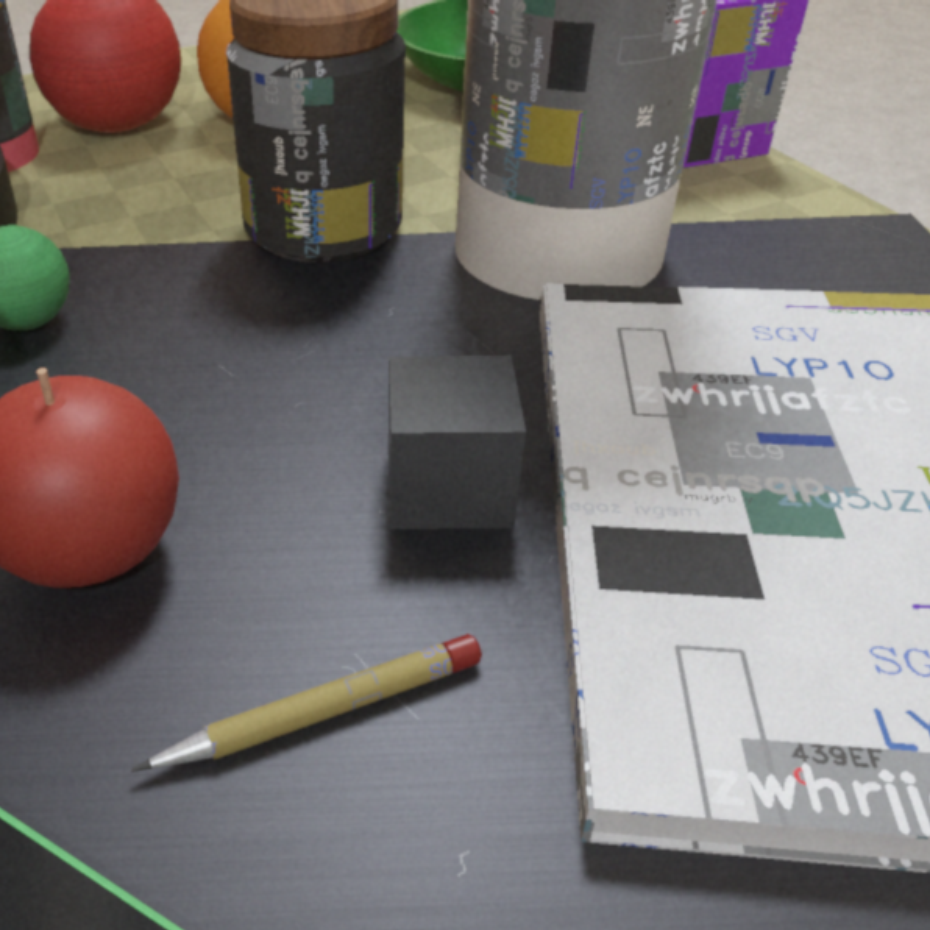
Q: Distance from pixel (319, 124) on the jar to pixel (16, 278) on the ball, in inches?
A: 5.1 inches
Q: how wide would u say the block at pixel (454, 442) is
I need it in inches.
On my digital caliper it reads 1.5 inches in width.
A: 1.5 inches
